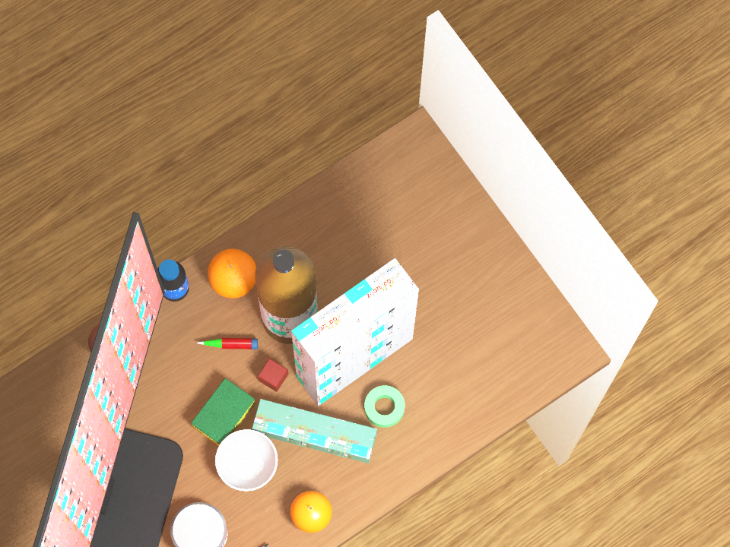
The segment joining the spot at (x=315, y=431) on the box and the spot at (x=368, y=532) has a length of 2.9 feet.
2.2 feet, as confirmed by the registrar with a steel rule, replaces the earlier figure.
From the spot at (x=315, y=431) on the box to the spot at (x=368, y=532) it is 2.2 feet.
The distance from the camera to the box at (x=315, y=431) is 7.3 feet.
